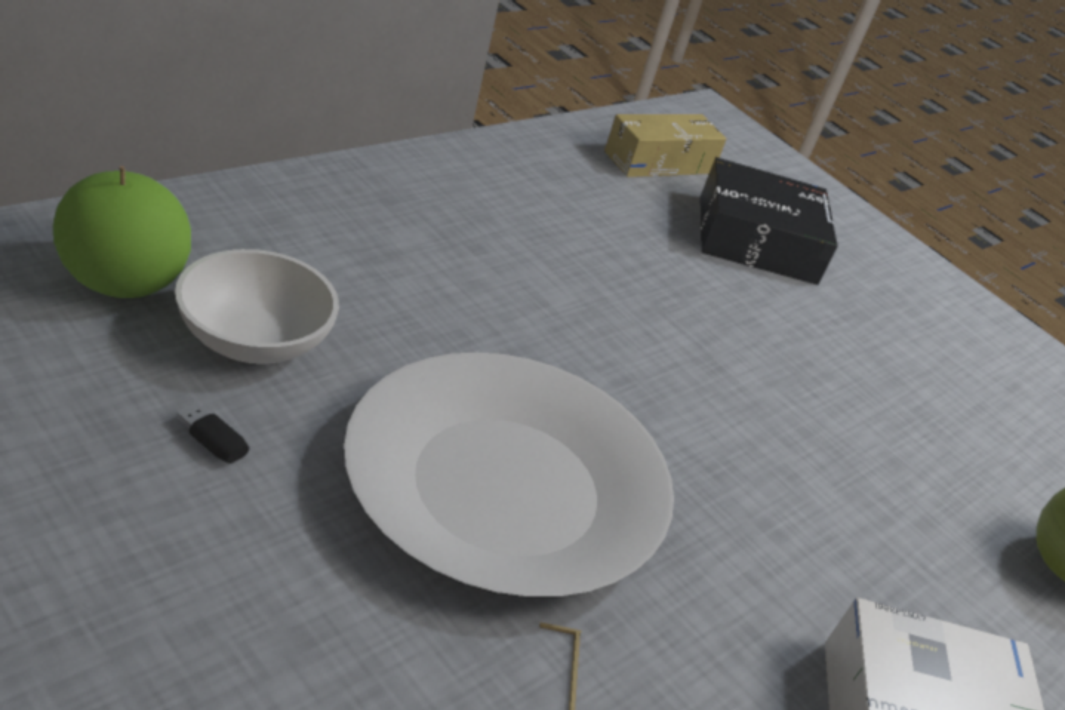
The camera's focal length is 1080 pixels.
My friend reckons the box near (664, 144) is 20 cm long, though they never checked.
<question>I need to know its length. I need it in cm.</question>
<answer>approximately 9.7 cm</answer>
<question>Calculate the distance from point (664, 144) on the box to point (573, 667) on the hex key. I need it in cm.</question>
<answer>approximately 49.1 cm</answer>
